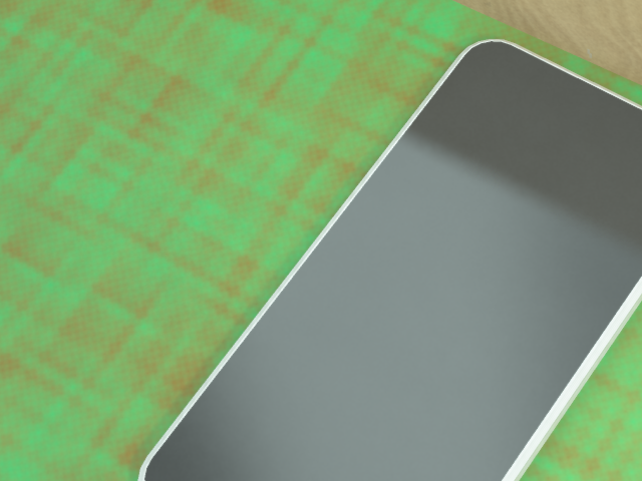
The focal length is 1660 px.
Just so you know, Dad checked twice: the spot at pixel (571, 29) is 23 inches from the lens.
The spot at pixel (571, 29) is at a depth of 23 inches.
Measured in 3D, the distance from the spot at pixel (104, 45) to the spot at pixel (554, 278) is 7.7 inches.
